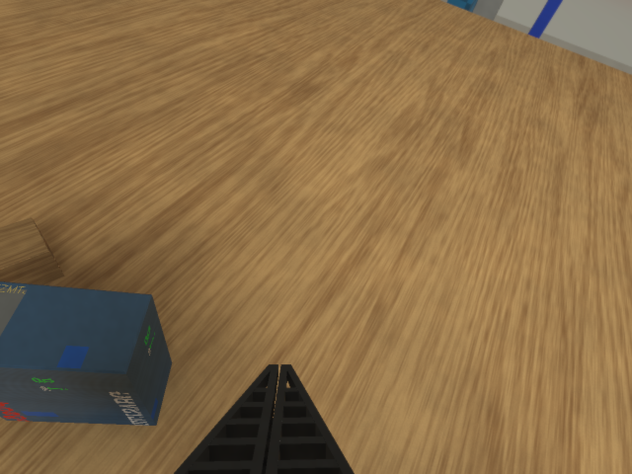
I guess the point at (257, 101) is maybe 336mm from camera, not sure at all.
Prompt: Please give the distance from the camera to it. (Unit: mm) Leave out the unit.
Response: 396

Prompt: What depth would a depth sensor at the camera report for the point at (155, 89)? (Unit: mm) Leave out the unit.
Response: 374

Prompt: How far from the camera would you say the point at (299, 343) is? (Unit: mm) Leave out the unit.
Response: 228

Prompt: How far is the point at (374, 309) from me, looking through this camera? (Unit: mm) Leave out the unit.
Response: 255

